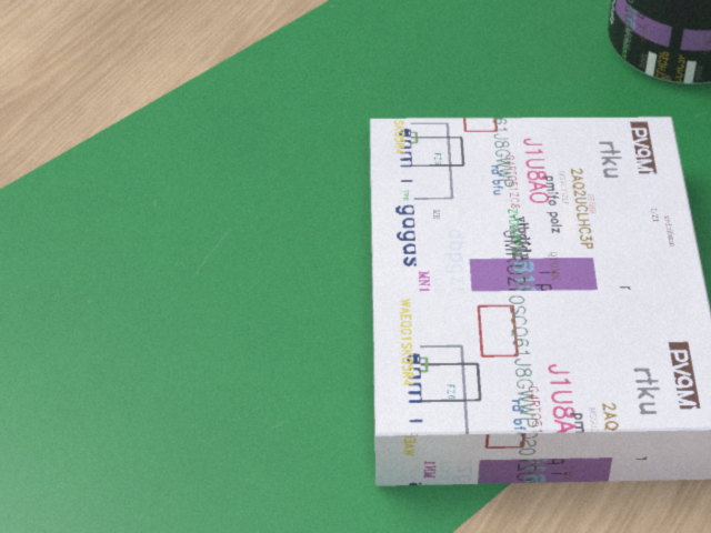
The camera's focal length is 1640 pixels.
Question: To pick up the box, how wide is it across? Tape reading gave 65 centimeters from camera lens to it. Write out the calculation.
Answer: Depth = 65.0 cm (your figure)
Endpoints: (372, 302), (707, 297)
Apparent size = √((707 − 372)² + (302 − 297)²) = 335 px
True size = depth × apparent size ÷ focal length = 65.0 × 335 ÷ 1640 = 13.3 cm
